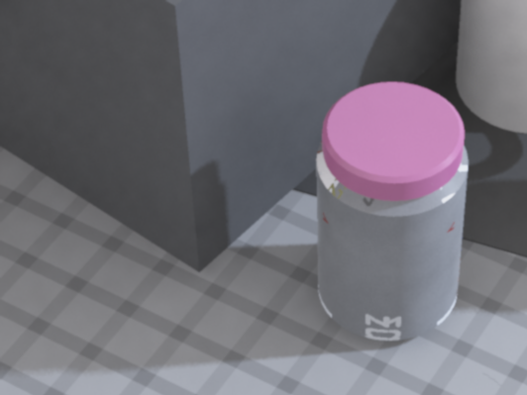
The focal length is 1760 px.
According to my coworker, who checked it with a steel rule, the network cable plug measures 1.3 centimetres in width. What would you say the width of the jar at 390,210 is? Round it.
Approx. 7 centimetres.
